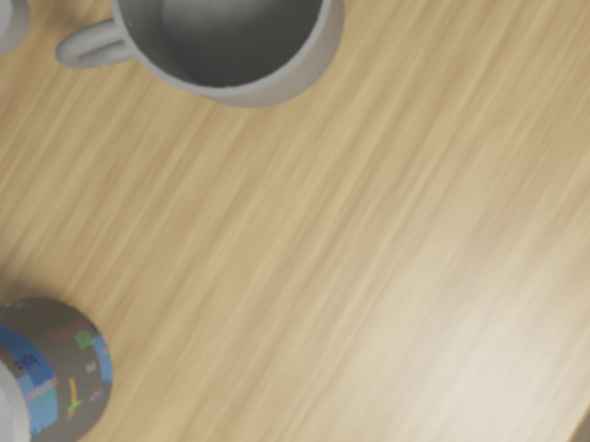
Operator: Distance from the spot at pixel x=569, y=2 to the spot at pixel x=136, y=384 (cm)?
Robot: 27.5 cm
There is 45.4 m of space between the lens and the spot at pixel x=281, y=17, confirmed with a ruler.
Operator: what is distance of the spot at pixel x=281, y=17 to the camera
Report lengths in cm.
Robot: 45.4 m can't be right. It looks like about 45.4 cm.
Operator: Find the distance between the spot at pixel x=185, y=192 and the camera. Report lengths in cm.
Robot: 46.7 cm
